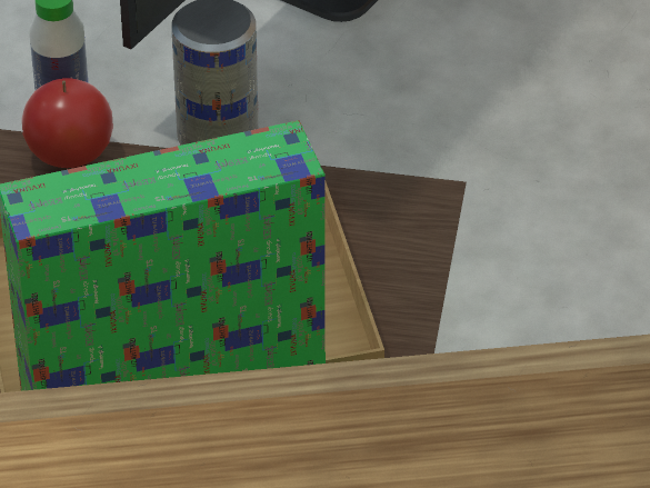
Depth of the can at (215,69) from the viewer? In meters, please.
2.06 m

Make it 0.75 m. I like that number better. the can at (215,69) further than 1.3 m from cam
yep

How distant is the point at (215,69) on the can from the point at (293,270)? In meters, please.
0.36 m

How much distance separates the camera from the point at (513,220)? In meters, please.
2.09 m

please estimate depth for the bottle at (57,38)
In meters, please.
2.12 m

